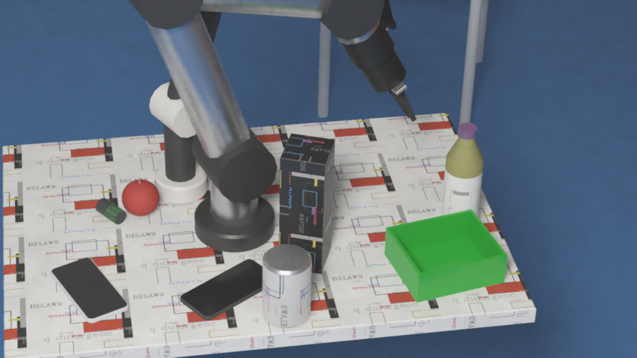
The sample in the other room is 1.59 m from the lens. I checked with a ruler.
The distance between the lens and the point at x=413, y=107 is 4.1 m.
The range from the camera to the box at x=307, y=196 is 2.33 m.
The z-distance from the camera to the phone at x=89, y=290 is 2.35 m.
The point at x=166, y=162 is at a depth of 2.54 m.
